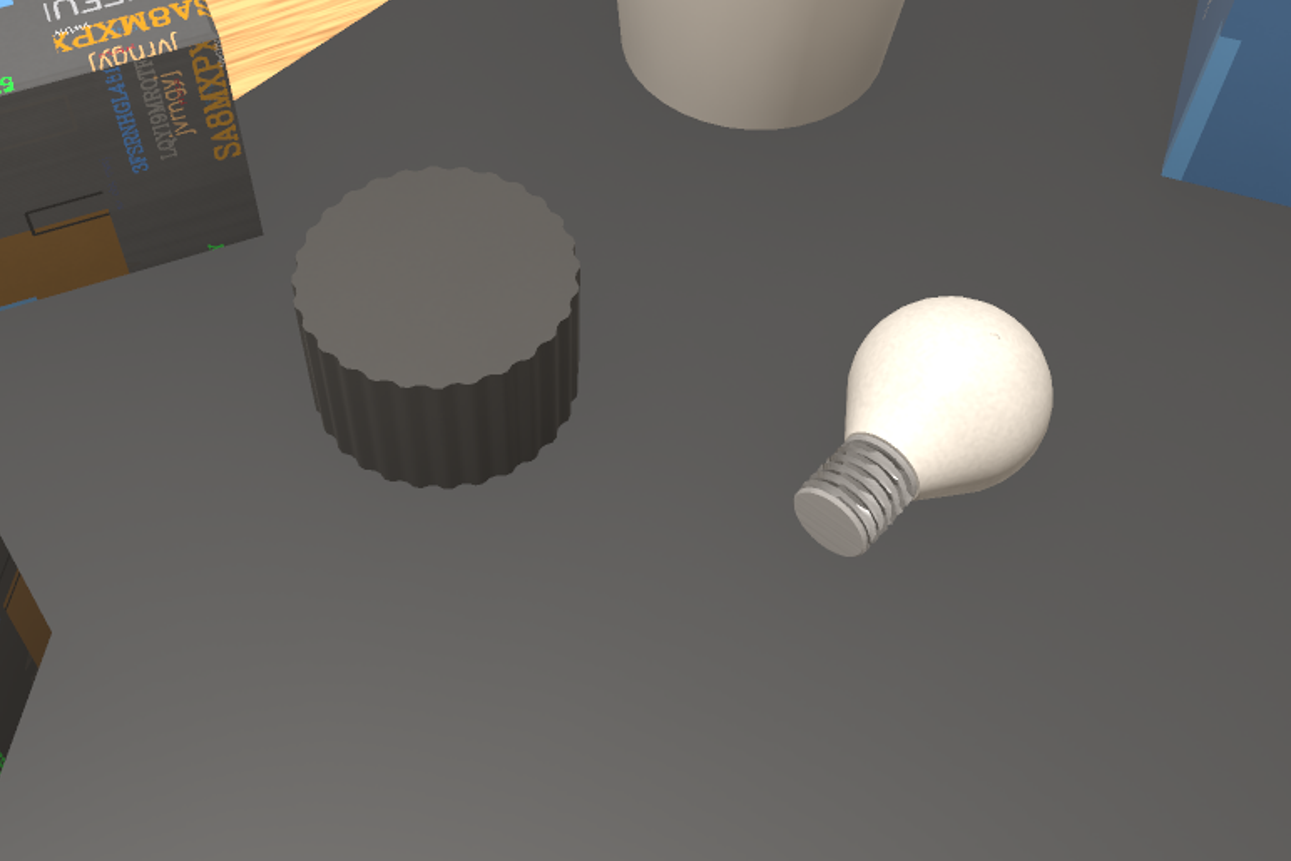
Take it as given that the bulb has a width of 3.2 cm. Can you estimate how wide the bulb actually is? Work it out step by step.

Real size ≈ 3.2 cm (given)
Answer: 3.2 cm
